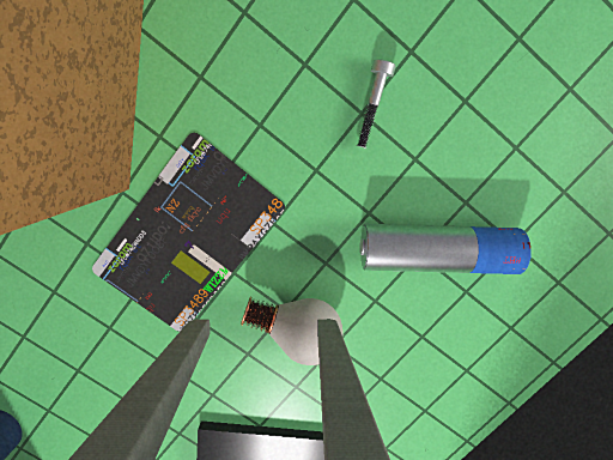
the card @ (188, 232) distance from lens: 18.3 cm
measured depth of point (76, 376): 20.4 cm
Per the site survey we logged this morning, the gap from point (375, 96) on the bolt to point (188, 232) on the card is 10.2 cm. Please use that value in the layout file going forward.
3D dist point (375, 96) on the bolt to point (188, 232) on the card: 10.2 cm
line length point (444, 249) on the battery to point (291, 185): 7.1 cm
